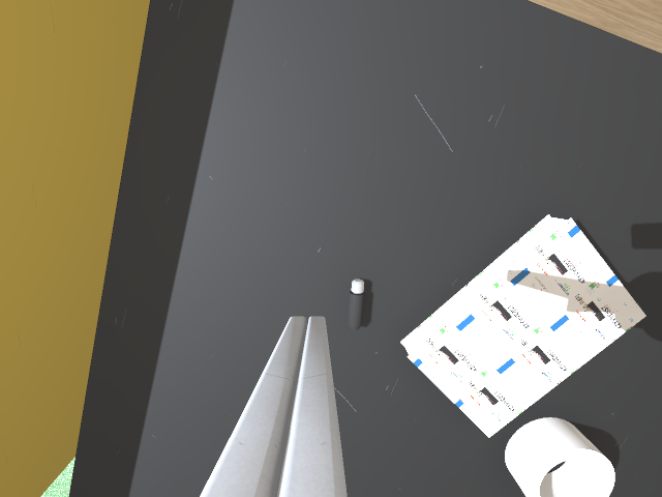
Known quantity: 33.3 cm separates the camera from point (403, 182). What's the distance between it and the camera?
The distance between the lens and point (403, 182) is 33.3 cm.
